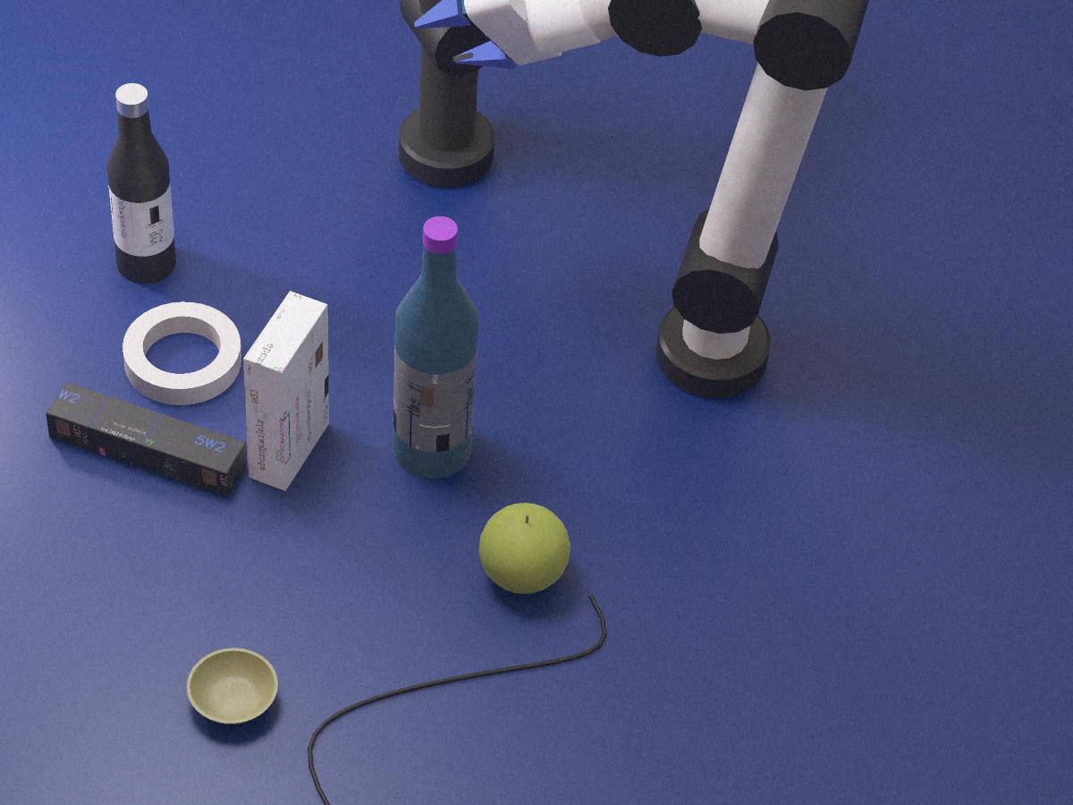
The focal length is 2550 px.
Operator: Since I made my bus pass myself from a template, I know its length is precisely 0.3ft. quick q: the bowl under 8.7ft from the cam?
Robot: yes
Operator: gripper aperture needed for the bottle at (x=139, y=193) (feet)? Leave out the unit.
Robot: 0.2
